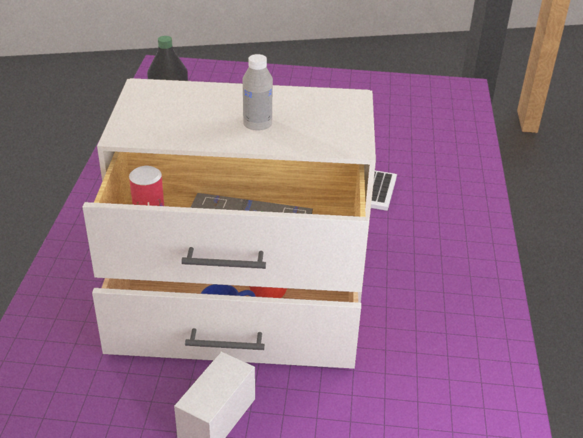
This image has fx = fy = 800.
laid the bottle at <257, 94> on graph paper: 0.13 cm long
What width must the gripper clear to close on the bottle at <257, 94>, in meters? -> About 0.05 m.
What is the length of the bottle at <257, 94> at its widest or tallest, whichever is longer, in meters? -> That 0.13 cm doesn't fit this picture. I'd estimate 0.13 m.
